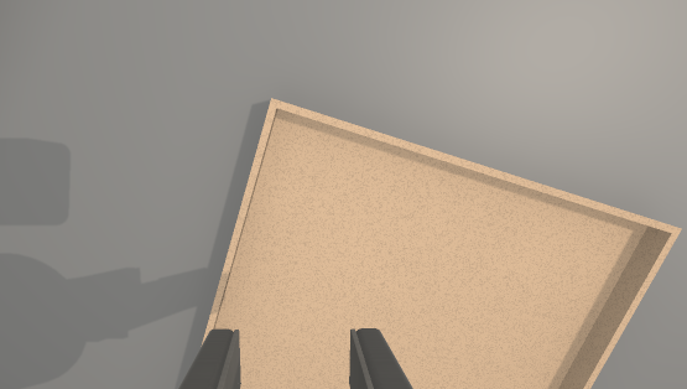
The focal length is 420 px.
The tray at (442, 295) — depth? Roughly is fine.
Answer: 9 inches
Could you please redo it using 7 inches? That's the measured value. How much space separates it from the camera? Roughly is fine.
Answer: 7 inches
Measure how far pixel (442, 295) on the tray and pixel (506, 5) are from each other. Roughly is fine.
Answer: 4 inches
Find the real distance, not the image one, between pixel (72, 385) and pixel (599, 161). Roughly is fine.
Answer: 10 inches
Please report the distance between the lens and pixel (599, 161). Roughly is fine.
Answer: 7 inches
